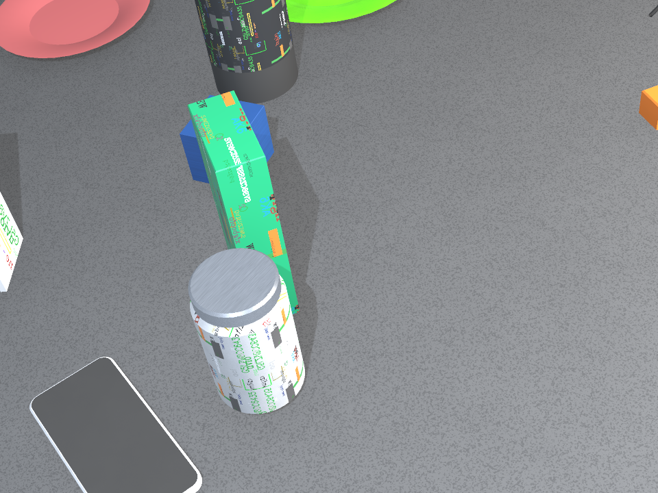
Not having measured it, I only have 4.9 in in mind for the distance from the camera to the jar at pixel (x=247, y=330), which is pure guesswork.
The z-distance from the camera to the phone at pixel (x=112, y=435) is 30.4 in.
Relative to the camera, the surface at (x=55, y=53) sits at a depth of 44.2 in.
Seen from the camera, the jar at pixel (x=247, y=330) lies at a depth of 27.7 in.
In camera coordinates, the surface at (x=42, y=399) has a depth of 31.7 in.
